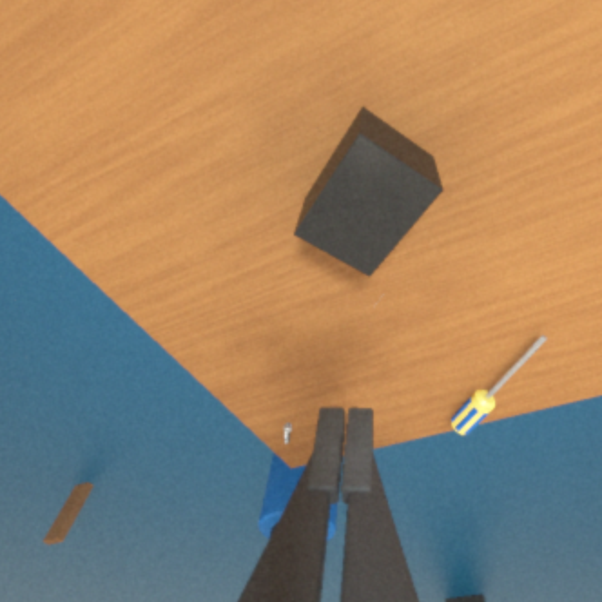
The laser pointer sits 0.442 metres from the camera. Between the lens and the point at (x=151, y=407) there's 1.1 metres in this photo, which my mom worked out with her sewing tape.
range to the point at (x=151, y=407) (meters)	1.1
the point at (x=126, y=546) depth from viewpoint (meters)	1.702
